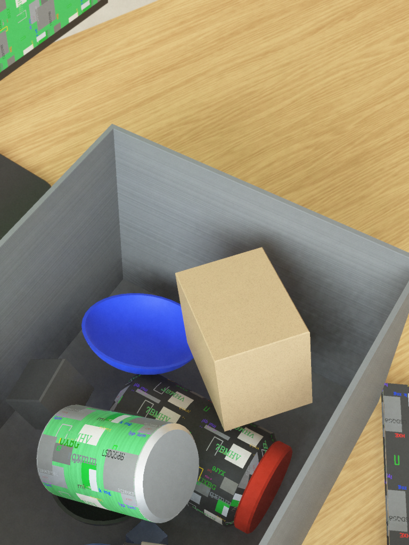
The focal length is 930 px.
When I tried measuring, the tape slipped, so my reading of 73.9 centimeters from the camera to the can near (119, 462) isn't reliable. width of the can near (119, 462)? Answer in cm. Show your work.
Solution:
Depth ≈ 70.6 cm
Edge pixels: (108, 509), (127, 414)
Apparent size = √((127 − 108)² + (509 − 414)²) = 97 px
Real size = depth × apparent size / focal length = 70.6 × 97 / 930 = 7.4 cm
